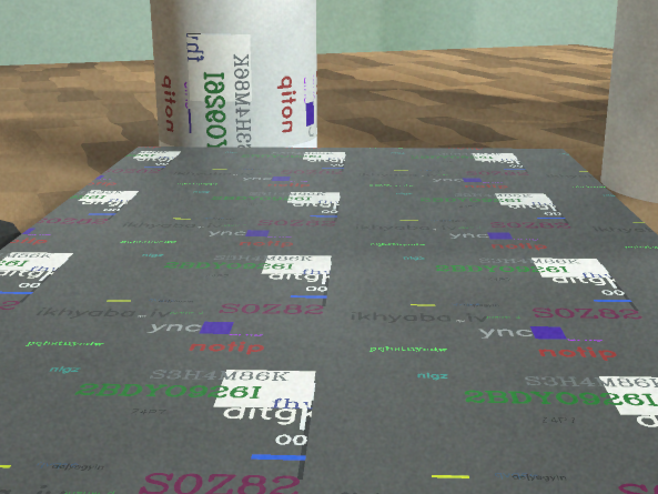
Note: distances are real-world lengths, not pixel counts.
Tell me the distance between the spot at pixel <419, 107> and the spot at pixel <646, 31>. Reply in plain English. The distance is about 21.6 cm.
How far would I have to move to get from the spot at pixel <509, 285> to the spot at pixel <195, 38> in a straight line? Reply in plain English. About 16.2 cm, straight-line.
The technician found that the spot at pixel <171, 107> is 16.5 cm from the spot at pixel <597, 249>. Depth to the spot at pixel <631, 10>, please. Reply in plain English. 27.6 cm from the camera.
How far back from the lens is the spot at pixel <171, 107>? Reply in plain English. Depth: 29 cm.
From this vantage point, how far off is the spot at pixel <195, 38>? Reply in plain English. The camera is 27.7 cm from the spot at pixel <195, 38>.
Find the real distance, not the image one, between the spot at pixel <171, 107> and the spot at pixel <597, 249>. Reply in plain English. Straight line: 16.5 cm.
